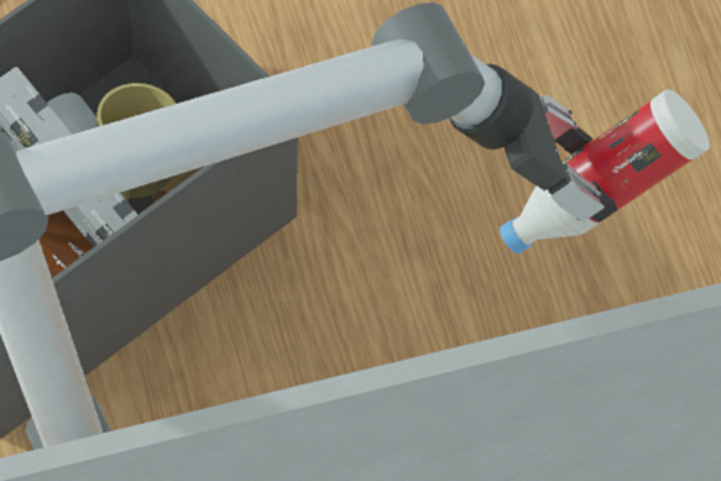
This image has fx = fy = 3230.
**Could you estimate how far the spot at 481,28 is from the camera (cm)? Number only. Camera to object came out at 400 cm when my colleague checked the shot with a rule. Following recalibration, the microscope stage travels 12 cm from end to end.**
400

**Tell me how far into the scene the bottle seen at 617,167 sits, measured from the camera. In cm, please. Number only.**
344

